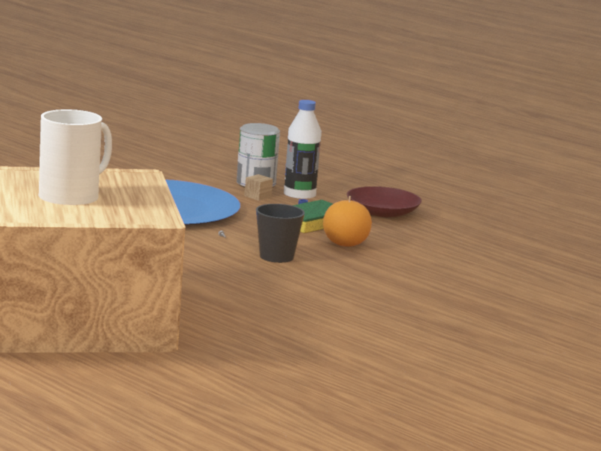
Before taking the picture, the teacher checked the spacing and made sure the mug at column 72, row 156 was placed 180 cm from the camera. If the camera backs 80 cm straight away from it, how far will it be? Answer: 260 cm.
